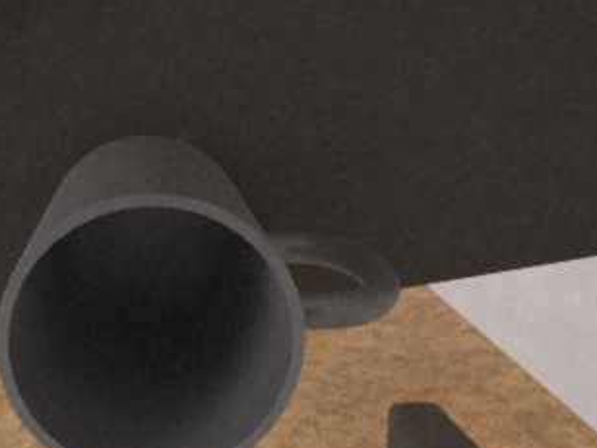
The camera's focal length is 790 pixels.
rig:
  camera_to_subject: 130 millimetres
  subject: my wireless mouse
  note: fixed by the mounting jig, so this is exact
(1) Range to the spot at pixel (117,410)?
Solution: It's about 221 millimetres away.
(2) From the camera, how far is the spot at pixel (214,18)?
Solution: Roughly 277 millimetres.
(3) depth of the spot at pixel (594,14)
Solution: Roughly 303 millimetres.
